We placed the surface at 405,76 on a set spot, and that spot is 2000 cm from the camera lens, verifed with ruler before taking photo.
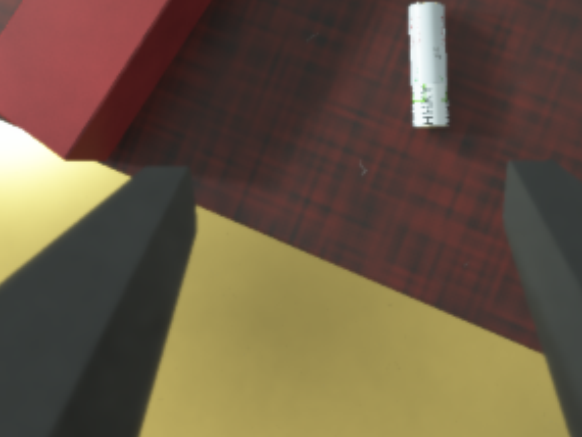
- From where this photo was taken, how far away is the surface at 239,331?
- ~123.4 cm
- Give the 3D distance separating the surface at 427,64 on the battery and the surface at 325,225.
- ~8 cm
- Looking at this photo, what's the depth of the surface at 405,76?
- I think there's been a mix-up: it looks like 28.6 cm, not 2000 cm.
